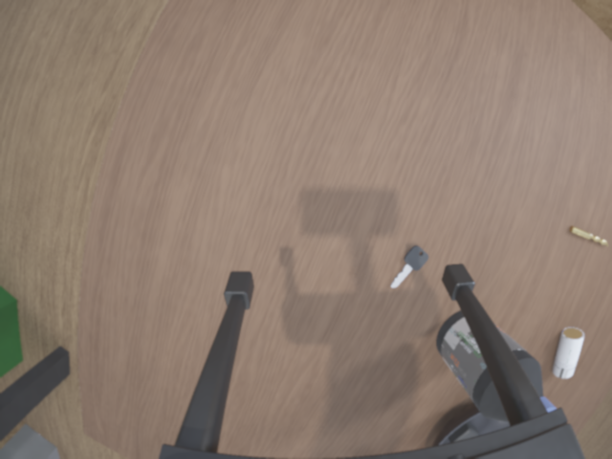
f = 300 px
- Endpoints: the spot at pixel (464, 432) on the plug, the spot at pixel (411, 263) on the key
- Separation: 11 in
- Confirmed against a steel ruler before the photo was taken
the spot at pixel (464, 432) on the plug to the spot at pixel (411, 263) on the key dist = 11 in
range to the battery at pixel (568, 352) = 12 in
